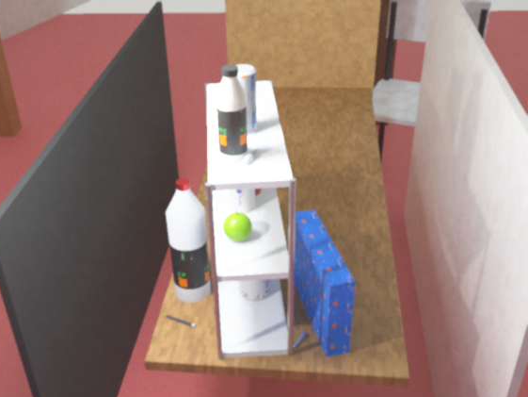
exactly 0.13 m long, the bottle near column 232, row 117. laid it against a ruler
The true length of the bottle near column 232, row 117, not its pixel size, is 0.13 m.
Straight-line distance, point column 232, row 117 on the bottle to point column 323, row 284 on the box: 0.29 m.
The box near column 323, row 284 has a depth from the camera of 0.97 m.
